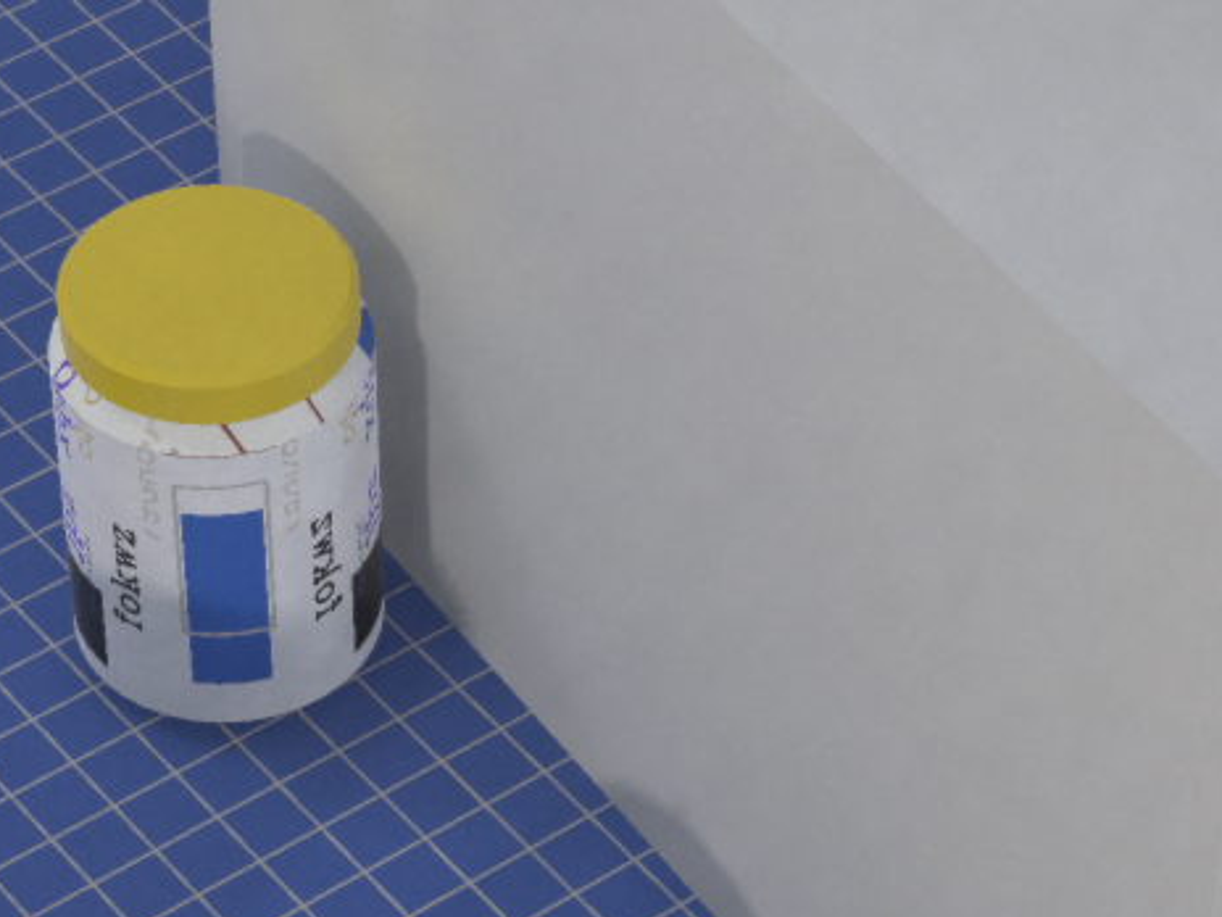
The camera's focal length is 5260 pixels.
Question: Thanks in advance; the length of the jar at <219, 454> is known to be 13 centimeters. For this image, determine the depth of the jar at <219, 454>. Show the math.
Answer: Physical span = 13.0 cm (given)
Edges: (206, 185), (225, 720)
Span in the image = √((225 − 206)² + (720 − 185)²) = 535 px
Distance = focal length × physical span / span in the image = 5260 × 13.0 / 535 = 127.8 cm
